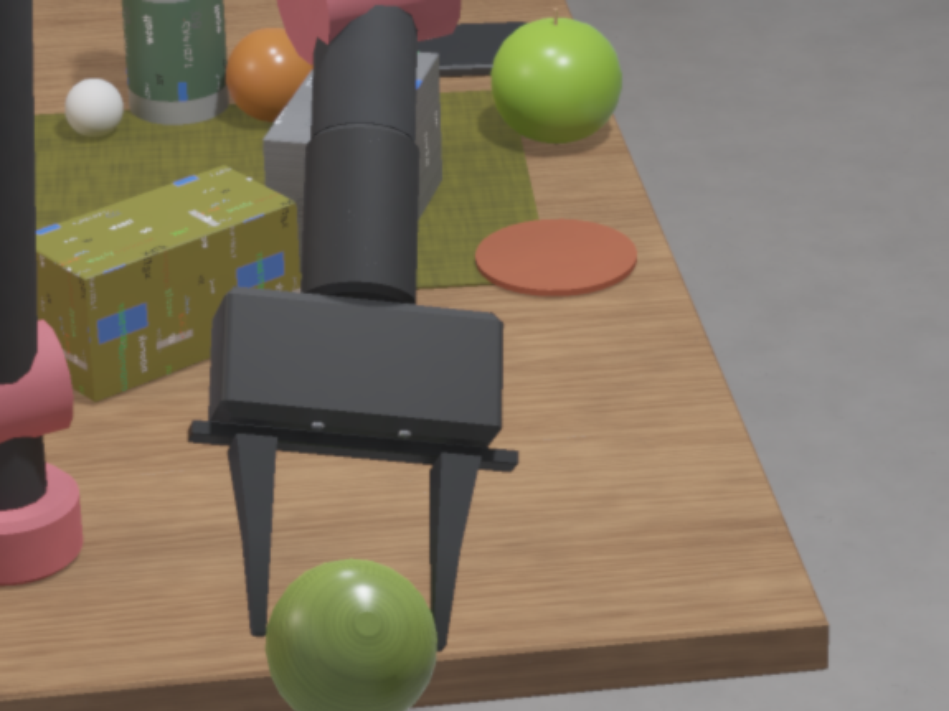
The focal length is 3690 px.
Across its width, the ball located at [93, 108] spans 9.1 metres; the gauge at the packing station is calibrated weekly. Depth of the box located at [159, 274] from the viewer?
1.92 metres
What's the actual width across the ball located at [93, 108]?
It looks closer to 0.03 metres, so I'd double-check that 9.1 metres.
